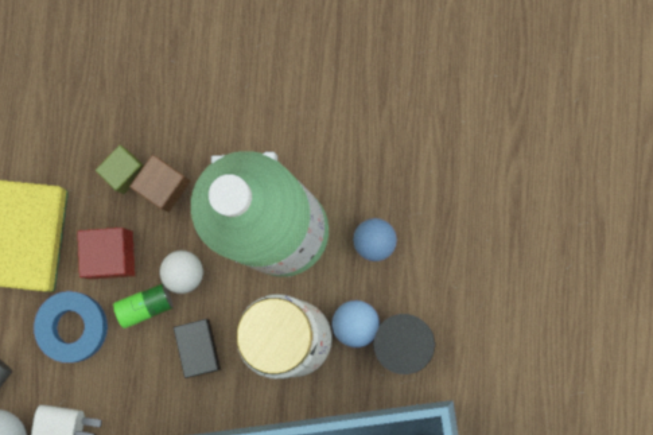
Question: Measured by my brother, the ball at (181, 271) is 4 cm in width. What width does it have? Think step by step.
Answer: Real span = 4.0 cm (from the question)
There's nothing to calculate: the width is 4.0 cm.
